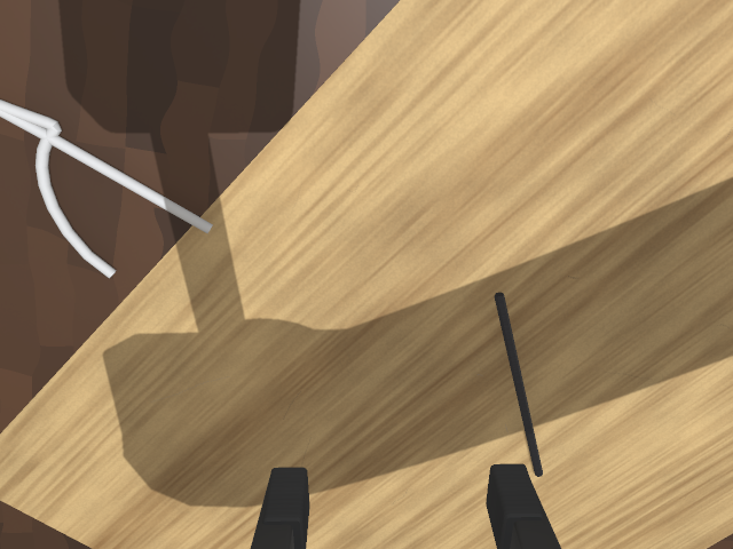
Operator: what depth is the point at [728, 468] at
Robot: 223 millimetres
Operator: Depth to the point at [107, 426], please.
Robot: 202 millimetres
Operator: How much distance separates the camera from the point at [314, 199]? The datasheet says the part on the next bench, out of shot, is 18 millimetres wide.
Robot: 168 millimetres
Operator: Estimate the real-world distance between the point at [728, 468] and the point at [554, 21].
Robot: 182 millimetres
